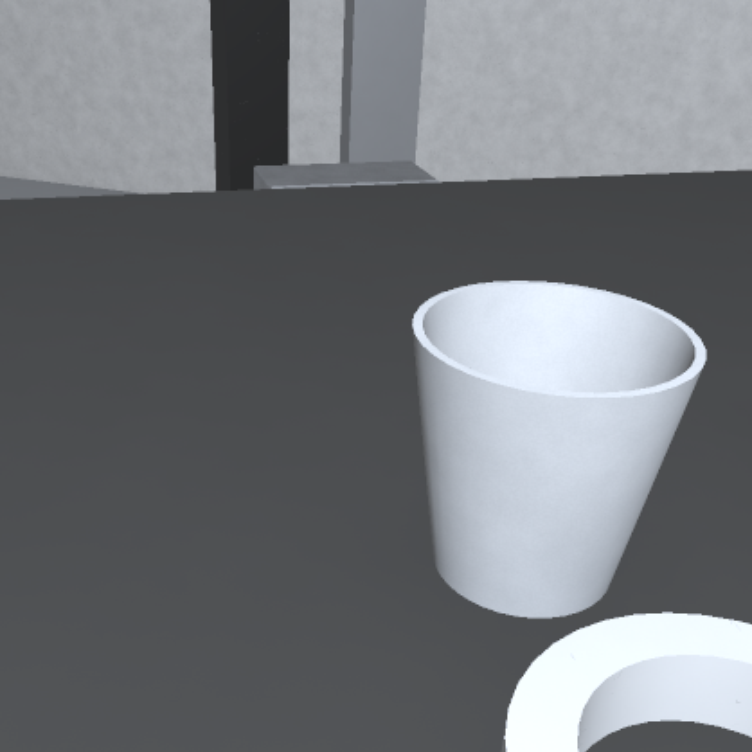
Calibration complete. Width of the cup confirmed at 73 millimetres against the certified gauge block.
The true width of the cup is 73 millimetres.
